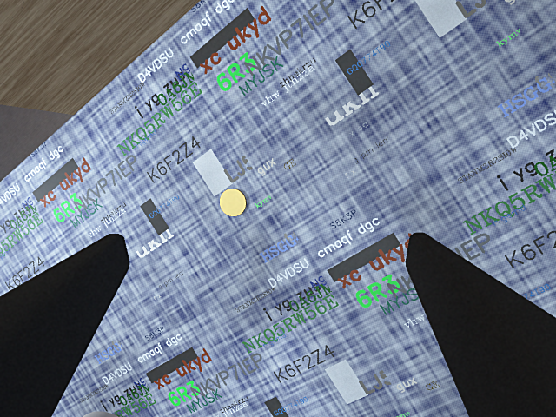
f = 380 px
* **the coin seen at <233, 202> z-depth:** 32.1 cm
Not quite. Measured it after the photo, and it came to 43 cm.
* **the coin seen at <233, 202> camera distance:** 43 cm
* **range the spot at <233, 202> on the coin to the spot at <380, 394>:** 27.2 cm
